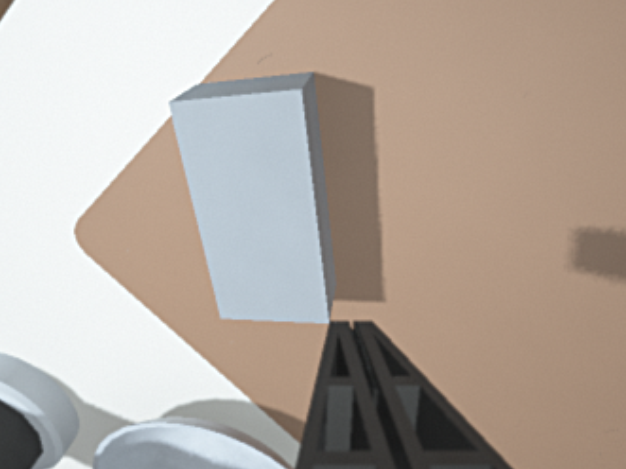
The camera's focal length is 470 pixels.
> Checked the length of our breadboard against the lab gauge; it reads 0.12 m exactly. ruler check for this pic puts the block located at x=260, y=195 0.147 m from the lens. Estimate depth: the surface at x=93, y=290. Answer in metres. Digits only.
0.214
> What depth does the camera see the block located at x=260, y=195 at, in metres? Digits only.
0.147
